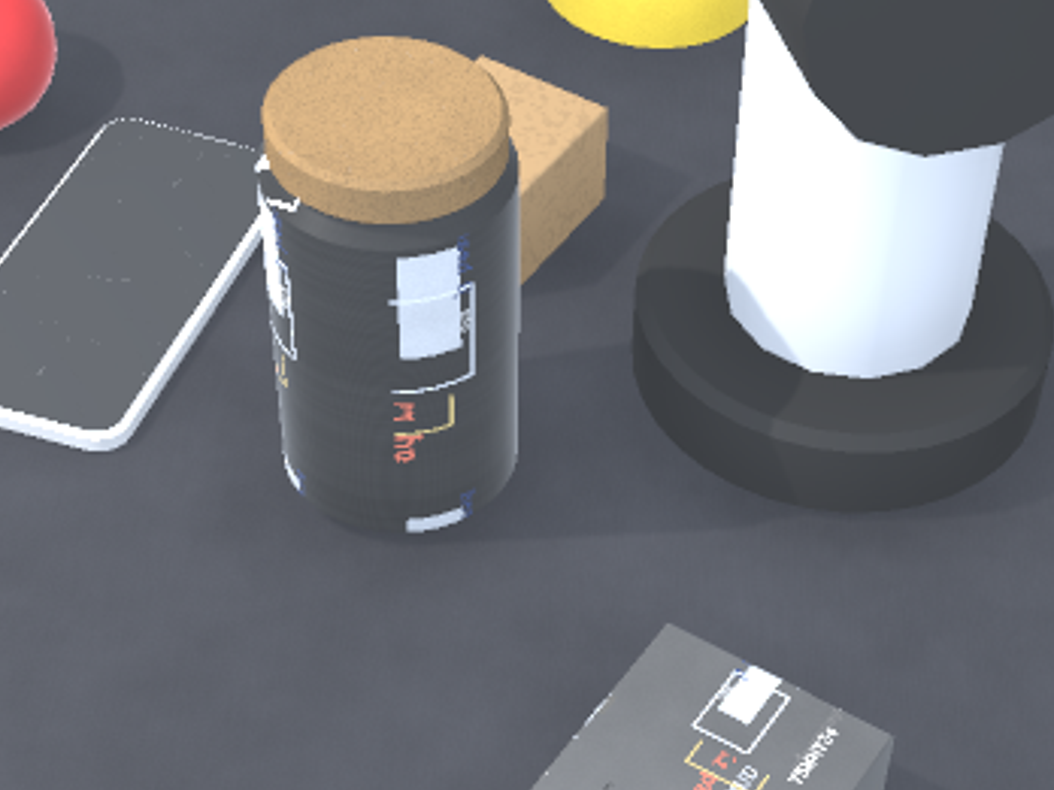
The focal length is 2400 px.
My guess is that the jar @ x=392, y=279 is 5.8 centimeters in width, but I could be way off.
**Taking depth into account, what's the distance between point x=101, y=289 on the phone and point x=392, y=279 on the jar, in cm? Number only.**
17.2

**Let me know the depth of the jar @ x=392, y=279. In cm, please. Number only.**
64

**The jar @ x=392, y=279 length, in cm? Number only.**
14.6

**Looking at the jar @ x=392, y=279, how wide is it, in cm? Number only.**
6.7

